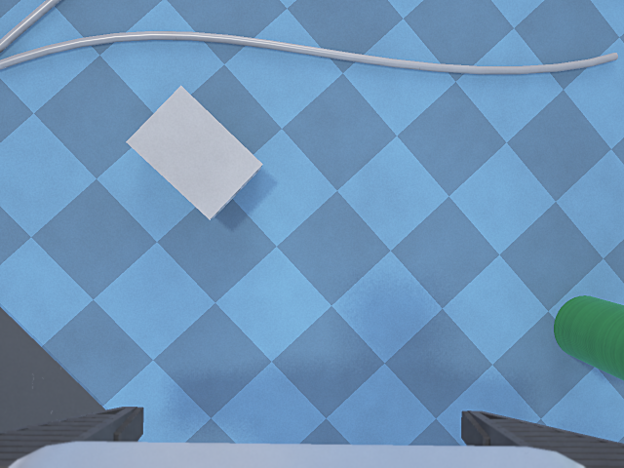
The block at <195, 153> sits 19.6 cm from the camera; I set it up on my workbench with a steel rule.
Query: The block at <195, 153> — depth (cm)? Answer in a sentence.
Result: That's given as 19.6 cm.
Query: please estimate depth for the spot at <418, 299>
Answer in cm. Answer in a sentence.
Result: The camera is 24.4 cm from the spot at <418, 299>.
